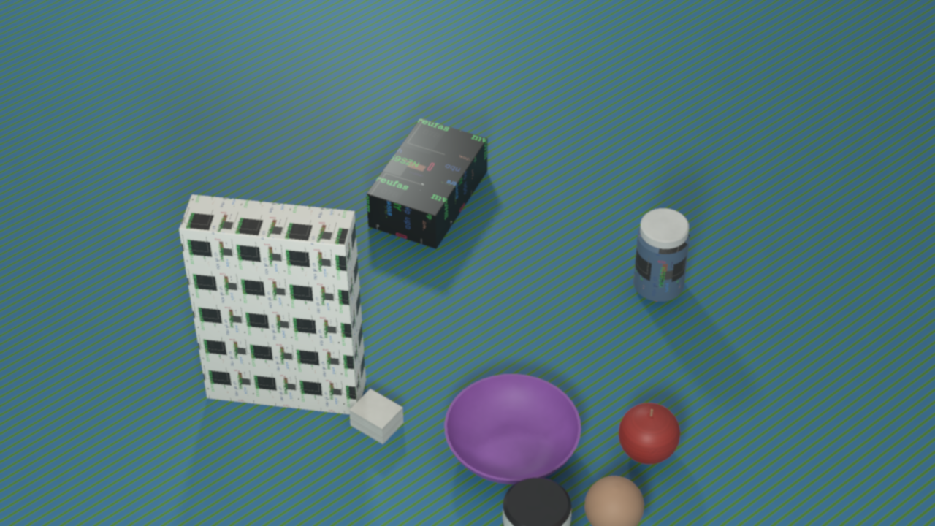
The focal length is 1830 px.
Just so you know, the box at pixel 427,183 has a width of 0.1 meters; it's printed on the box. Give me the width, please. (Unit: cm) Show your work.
True span ≈ 10.0 cm (your figure)
Answer: 10.0 cm
